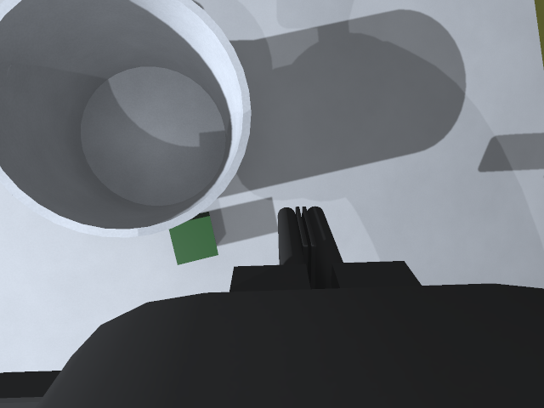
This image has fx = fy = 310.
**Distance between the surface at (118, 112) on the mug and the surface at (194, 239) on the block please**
8.8 cm

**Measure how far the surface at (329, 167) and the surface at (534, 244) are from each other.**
20 cm

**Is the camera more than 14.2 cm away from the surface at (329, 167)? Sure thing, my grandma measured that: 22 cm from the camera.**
yes

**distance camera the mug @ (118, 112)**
18.4 cm

